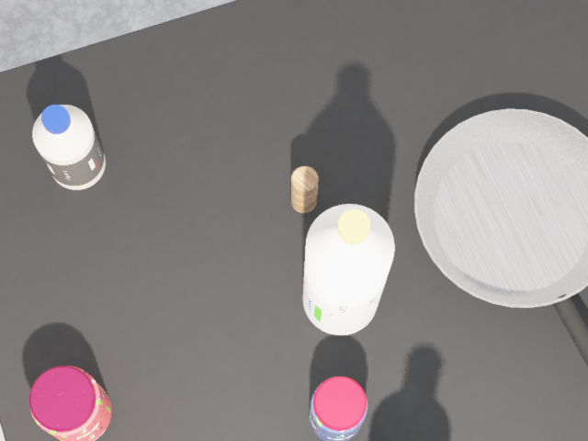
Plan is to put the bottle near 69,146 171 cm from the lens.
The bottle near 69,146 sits 139 cm from the camera.
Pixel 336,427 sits 131 cm from the camera.
